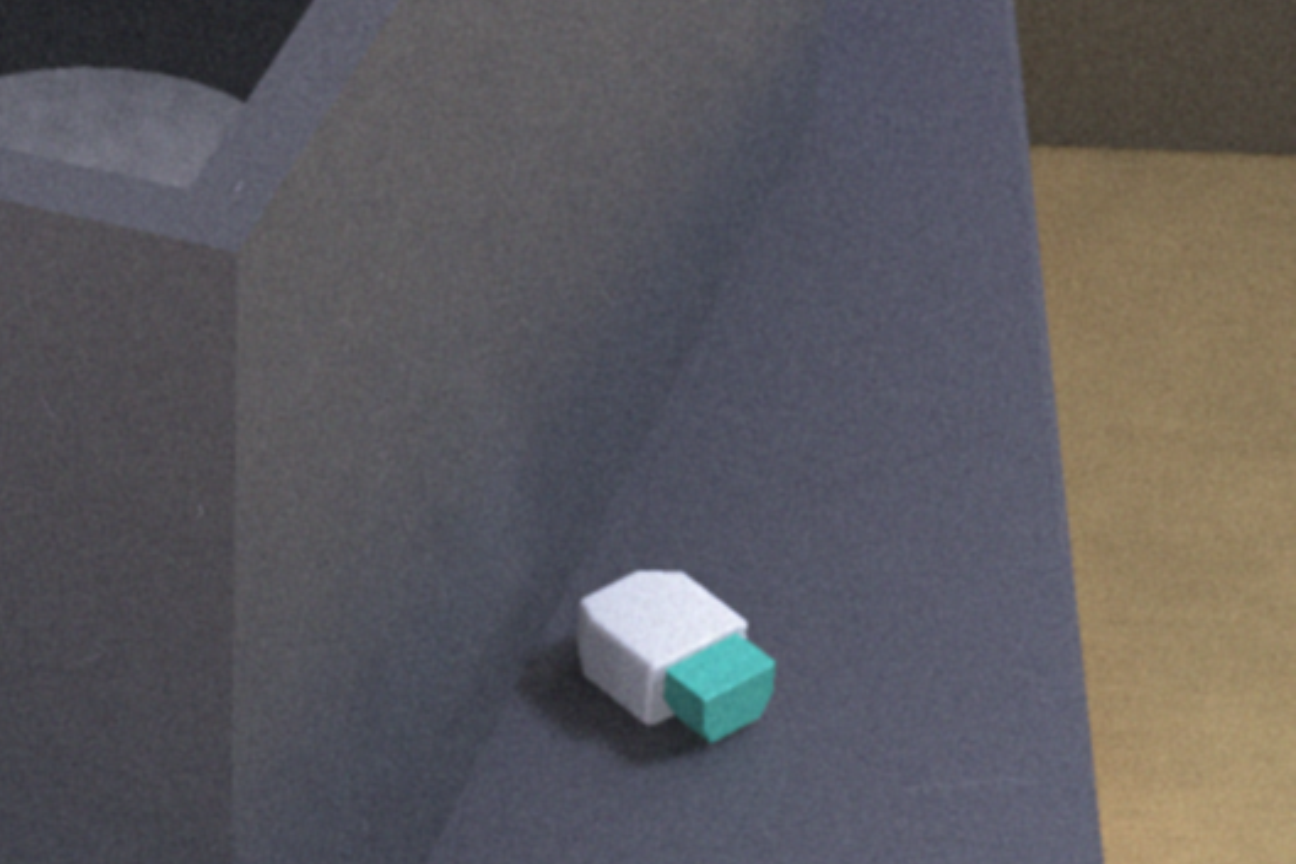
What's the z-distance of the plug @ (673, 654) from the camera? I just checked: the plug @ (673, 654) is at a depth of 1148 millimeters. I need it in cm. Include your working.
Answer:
Distance ≈ 114.8 cm (your figure)
Answer: 114.8 cm
